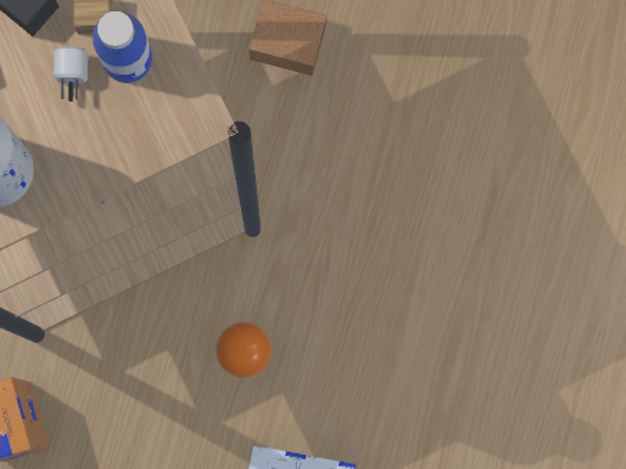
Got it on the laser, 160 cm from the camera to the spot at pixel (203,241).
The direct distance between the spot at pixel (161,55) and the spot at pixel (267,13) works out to 48 cm.
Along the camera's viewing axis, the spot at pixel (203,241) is 160 cm out.
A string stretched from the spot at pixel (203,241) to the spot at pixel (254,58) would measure 18 cm.
